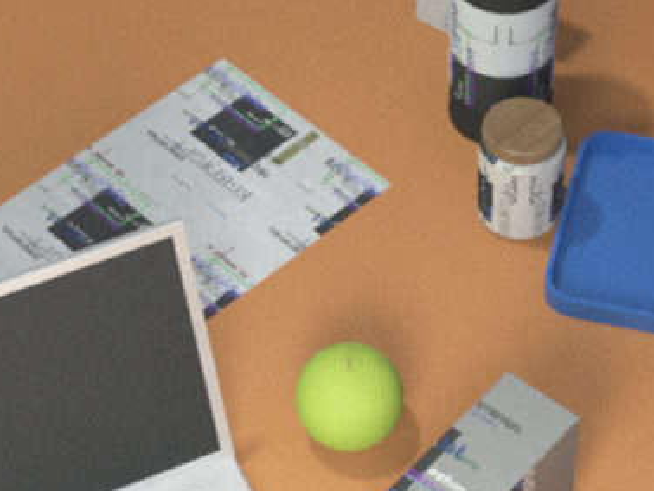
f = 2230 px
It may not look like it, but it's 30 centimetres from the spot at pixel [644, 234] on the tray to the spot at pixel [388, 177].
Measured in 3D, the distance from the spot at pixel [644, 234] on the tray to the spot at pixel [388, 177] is 30 centimetres.
